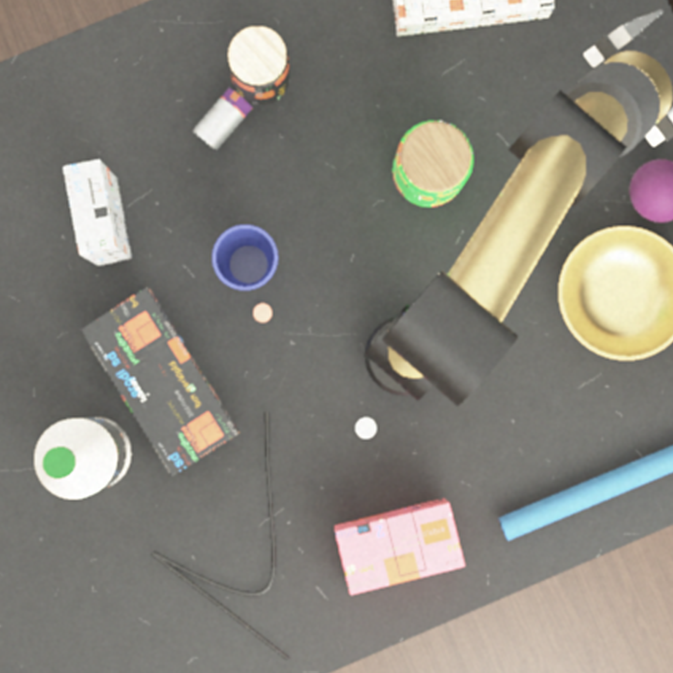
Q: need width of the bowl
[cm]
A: It measures about 14 cm.
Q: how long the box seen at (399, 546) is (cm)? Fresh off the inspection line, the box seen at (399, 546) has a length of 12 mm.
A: I think there's been a mix-up: it looks like 12 cm, not 12 mm.
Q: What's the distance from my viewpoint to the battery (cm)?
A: About 211 cm.
